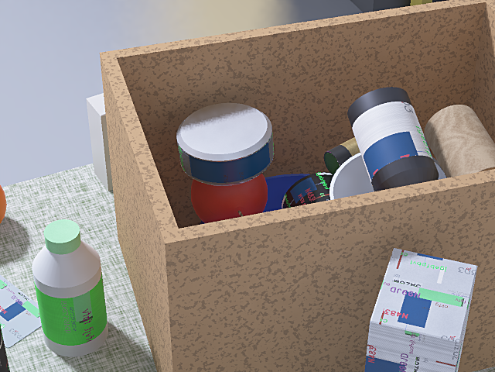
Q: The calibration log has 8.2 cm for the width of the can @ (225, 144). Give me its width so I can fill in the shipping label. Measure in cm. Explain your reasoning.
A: True span ≈ 8.2 cm, as given
So the width is 8.2 cm.
